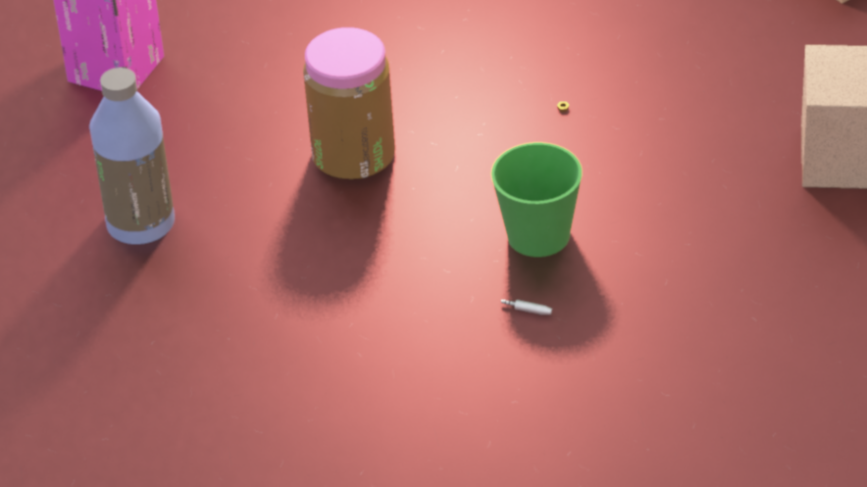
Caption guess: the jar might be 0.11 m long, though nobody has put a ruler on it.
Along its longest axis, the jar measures 0.14 m.
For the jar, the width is 0.08 m.
